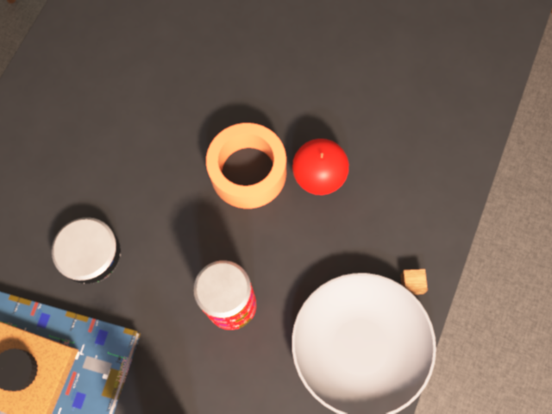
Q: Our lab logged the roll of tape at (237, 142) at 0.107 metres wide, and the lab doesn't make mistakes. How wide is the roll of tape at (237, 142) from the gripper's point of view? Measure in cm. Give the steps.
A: Physical span = 10.7 cm (given)
So the width is 10.7 cm.
